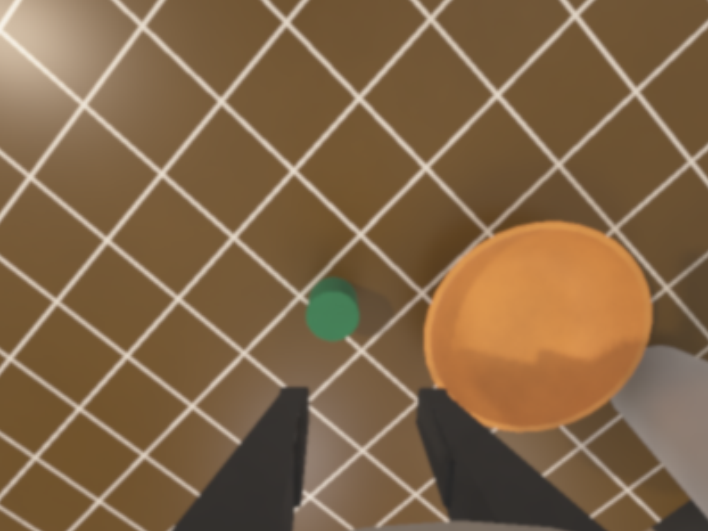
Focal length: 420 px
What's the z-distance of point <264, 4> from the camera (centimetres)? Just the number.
18.4

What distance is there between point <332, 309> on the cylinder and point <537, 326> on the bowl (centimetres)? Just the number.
10.9

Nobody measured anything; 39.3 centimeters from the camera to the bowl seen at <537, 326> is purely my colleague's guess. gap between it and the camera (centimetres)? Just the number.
22.2

